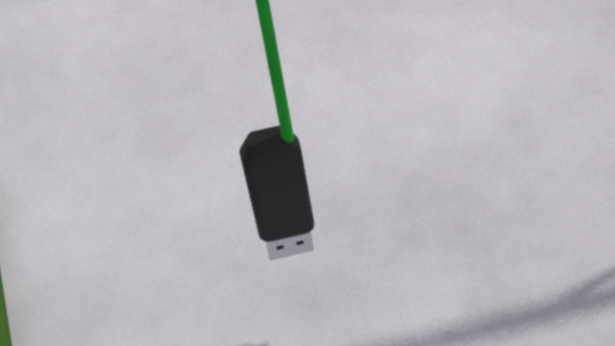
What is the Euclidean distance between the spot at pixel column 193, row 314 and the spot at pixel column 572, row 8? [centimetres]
About 15.7 cm apart.
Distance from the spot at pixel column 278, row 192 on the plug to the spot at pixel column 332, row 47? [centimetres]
Approximately 13.2 cm.
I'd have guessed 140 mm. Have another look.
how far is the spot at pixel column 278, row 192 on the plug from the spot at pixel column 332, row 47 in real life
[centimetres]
It's about 13.2 cm.
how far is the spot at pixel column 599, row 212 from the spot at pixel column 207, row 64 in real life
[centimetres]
It comes to 13.4 cm.
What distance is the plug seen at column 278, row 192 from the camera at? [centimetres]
The depth is 42.5 cm.
